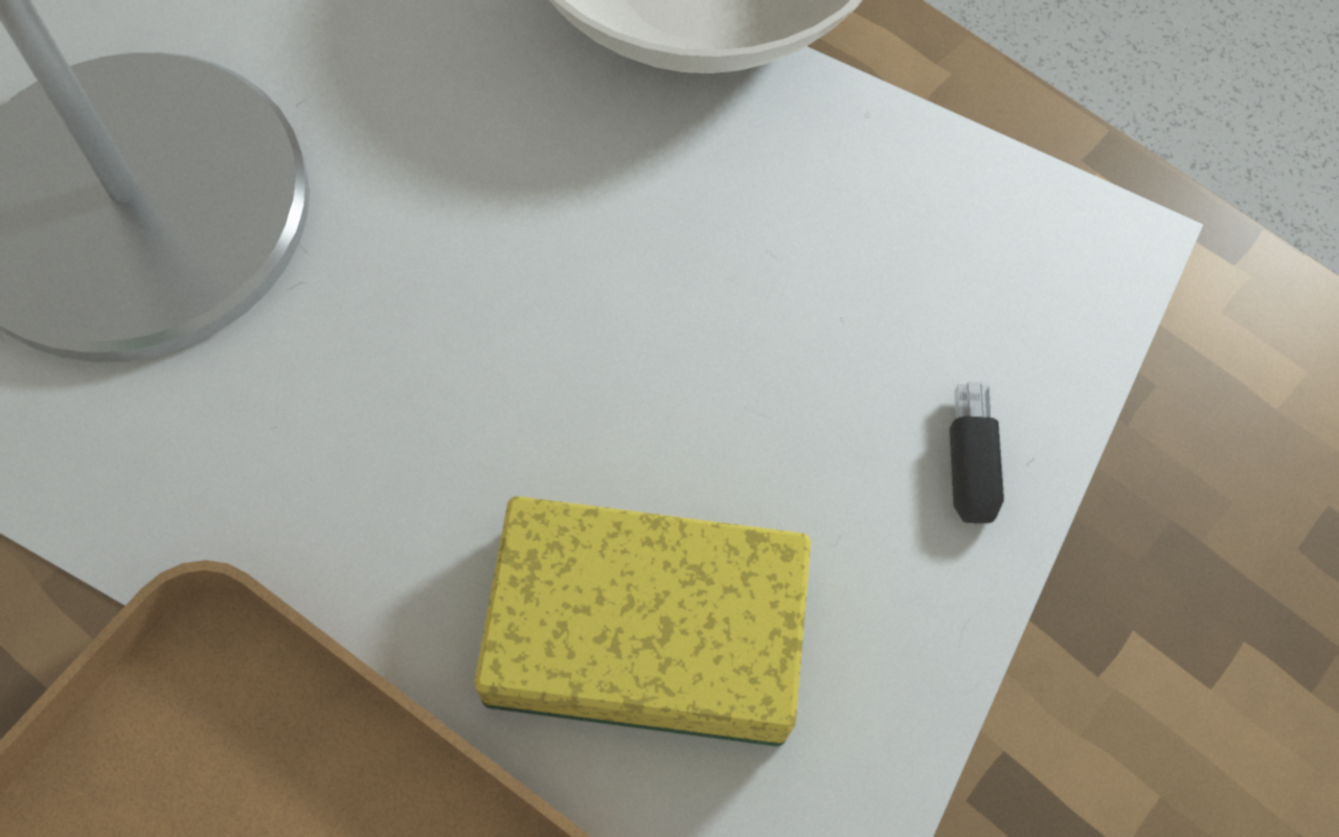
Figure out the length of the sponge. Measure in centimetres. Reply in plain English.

Somewhere around 10.3 cm.

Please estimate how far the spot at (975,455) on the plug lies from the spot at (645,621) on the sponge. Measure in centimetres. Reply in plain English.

I'd say 13.7 cm.

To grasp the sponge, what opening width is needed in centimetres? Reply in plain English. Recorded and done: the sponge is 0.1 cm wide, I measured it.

About 7.1 cm, going by the photo. Is 0.1 cm a typo?

